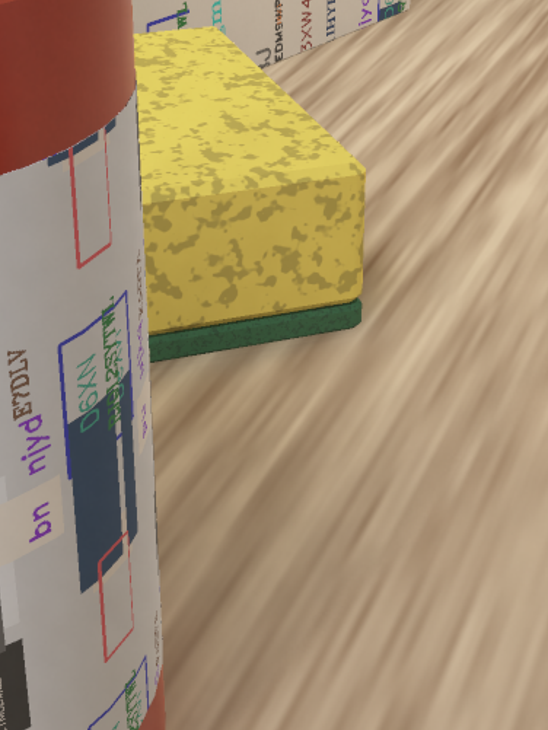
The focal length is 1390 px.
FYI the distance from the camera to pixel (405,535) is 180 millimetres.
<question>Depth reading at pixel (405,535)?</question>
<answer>180 millimetres.</answer>
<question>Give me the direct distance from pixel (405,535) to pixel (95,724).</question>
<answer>63 millimetres</answer>
